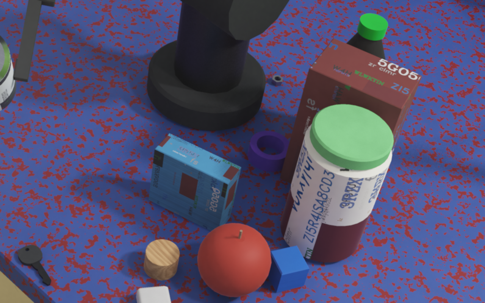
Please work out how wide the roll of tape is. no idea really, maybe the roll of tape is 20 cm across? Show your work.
Distance from the camera ≈ 97.7 cm
Edges: (248, 145), (285, 155)
Apparent span = √((285 − 248)² + (155 − 145)²) = 38 px
Focal length ≈ 870 px
Actual span = distance from the camera × apparent span ÷ focal length = 97.7 × 38 ÷ 870 = 4.3 cm
